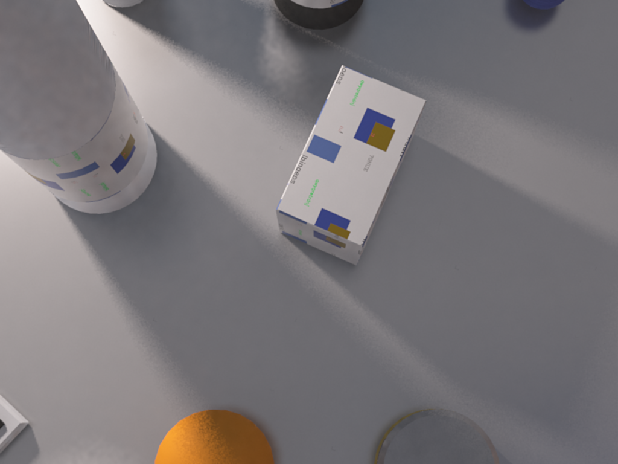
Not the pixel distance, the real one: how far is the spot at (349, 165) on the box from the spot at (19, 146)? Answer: 21.7 centimeters
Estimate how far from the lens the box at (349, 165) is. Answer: 63 centimeters
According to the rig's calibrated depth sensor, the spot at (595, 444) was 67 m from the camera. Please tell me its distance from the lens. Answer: About 67.4 centimeters, going by the photo. Is 67 m a typo?
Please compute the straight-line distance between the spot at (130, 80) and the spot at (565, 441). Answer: 42.4 centimeters
